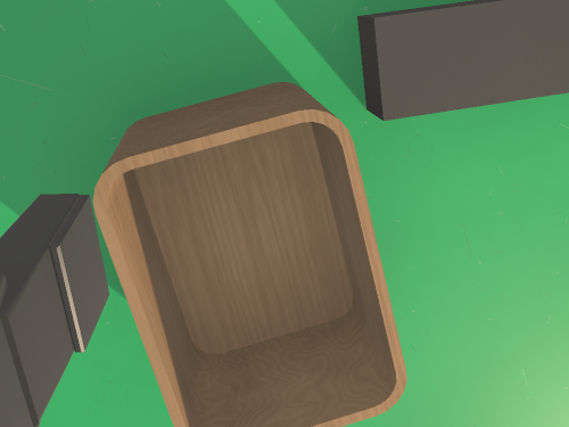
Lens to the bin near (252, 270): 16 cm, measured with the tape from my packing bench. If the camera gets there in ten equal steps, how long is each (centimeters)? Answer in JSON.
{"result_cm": 1.6}
